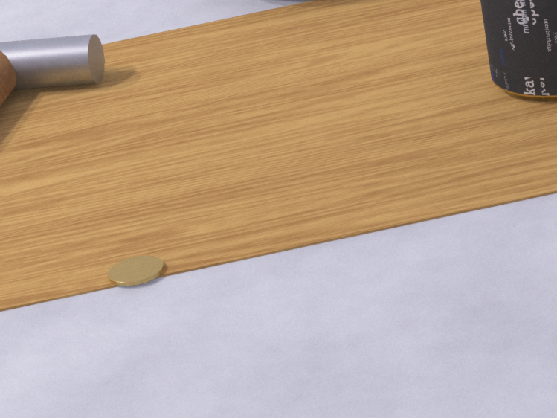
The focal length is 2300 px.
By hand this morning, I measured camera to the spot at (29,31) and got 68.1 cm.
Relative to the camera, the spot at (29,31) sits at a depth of 68.1 cm.
